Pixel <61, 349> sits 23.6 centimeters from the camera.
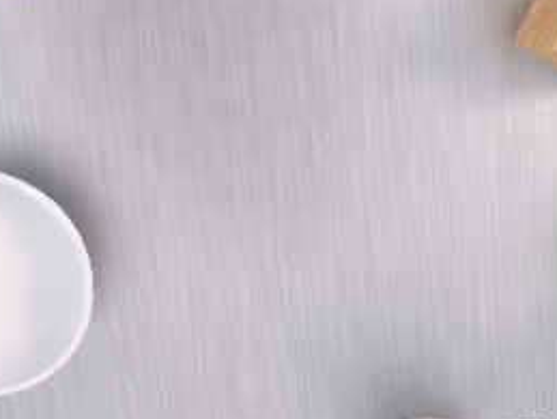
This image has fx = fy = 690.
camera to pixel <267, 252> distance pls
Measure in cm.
24.5 centimetres
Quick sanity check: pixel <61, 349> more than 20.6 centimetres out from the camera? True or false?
True
